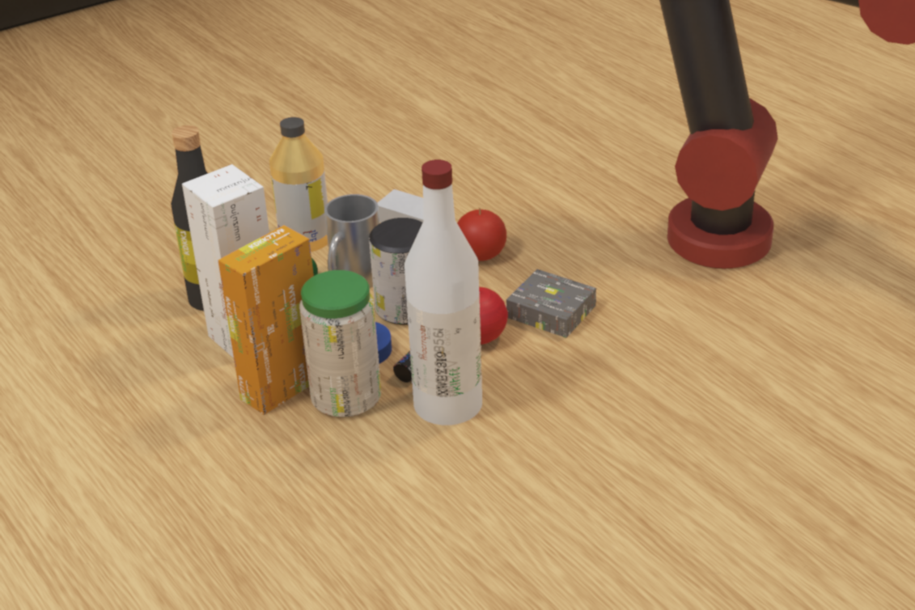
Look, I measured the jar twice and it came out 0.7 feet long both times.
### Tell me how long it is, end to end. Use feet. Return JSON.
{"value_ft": 0.7}

